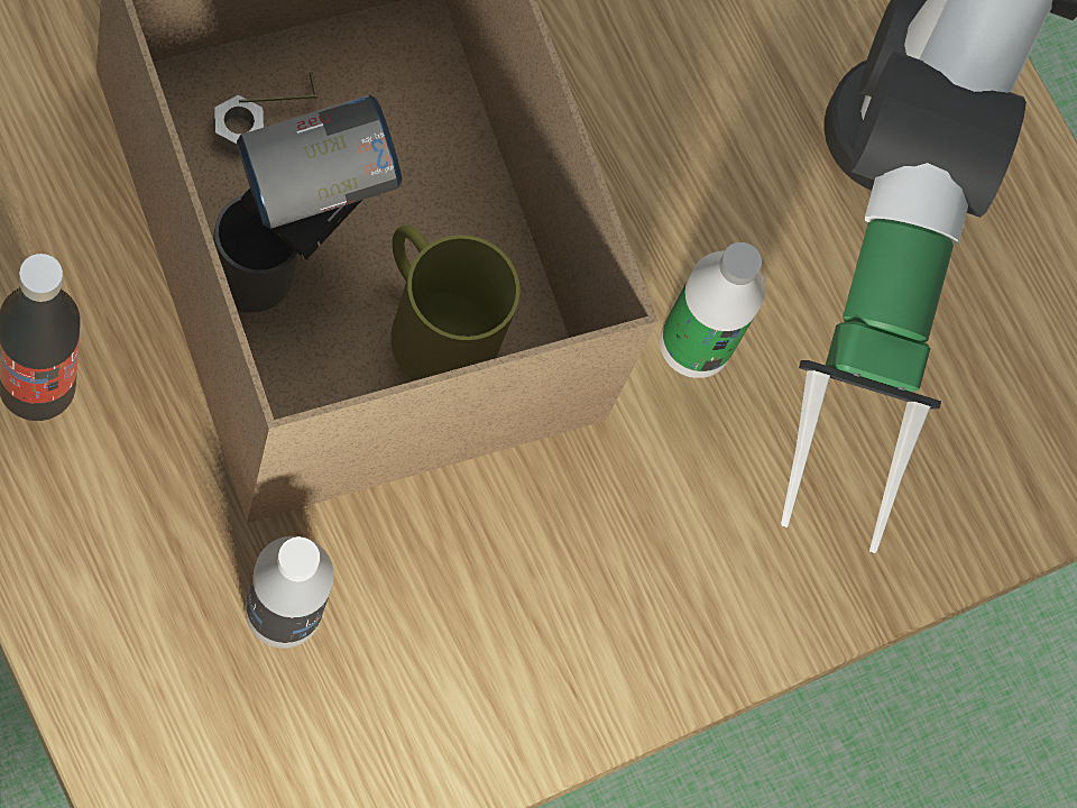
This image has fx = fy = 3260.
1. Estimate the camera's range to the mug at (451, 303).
roughly 2.61 meters
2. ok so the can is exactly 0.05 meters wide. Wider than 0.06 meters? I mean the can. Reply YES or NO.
NO
